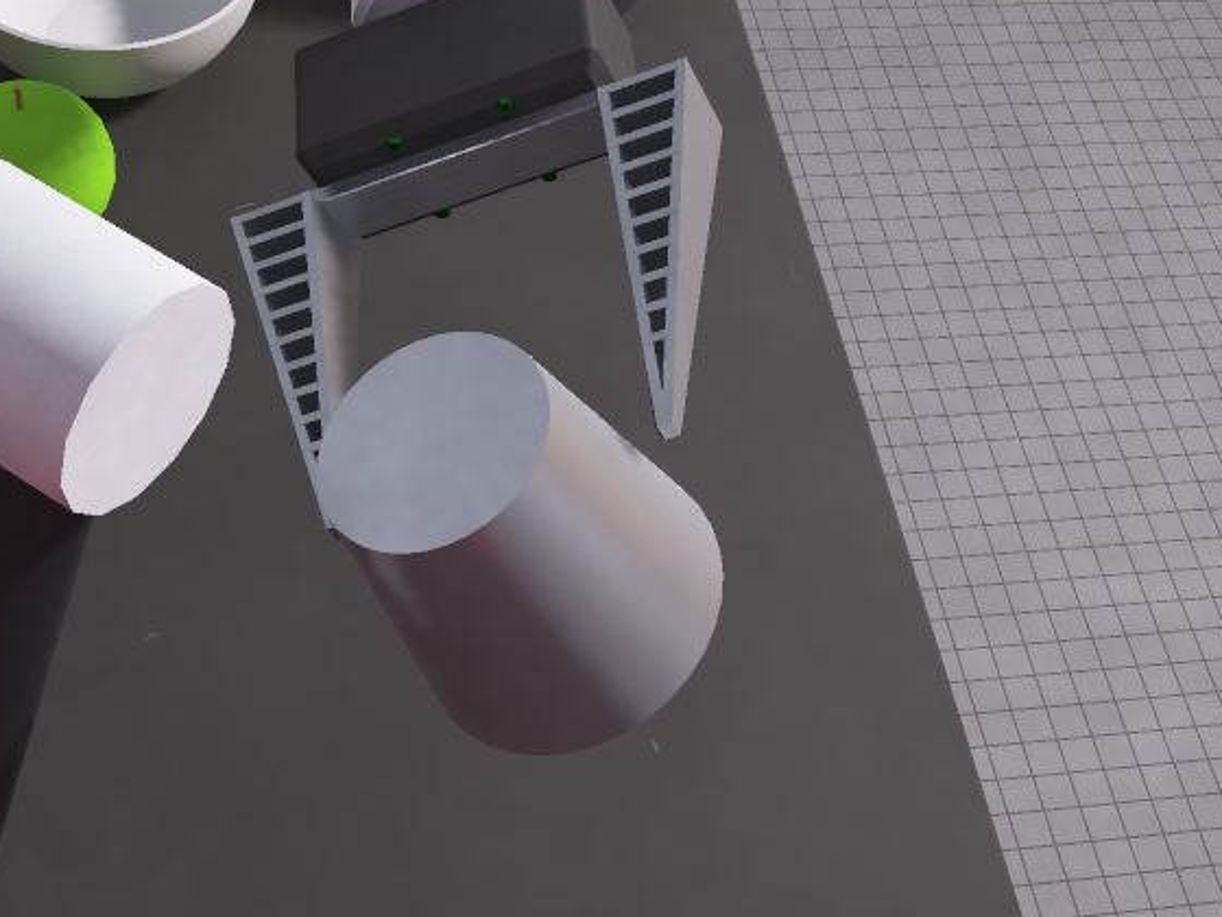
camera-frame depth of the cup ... 49 cm.
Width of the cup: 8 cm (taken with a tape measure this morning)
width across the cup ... 8 cm.
